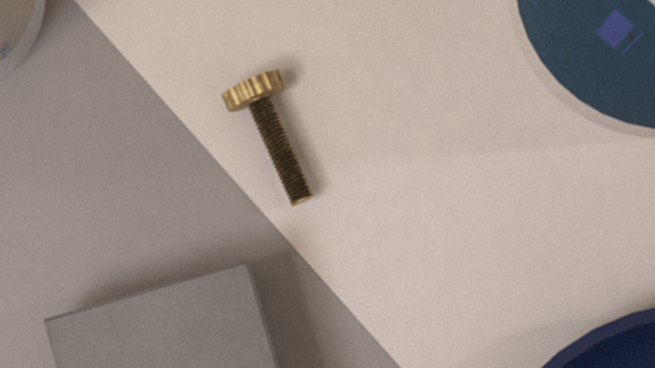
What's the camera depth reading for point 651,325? approx. 443 mm
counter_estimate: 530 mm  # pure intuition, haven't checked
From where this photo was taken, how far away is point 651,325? approx. 443 mm
